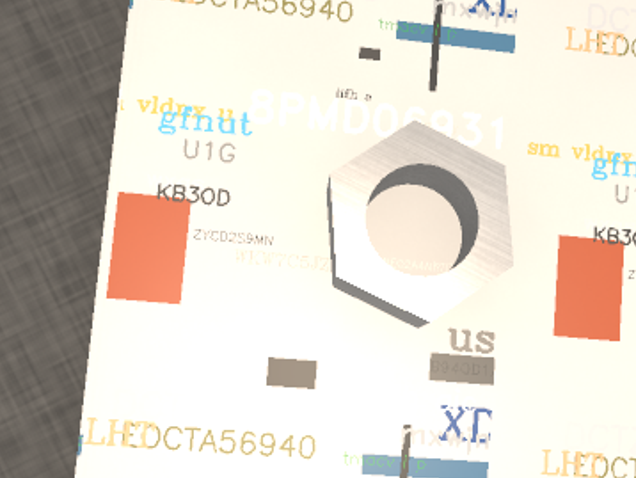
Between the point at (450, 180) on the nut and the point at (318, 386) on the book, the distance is 56 mm.
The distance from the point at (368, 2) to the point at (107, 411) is 114 mm.
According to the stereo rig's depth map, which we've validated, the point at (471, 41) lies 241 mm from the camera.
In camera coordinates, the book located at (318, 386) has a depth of 226 mm.
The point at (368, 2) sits 242 mm from the camera.
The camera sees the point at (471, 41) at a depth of 241 mm.
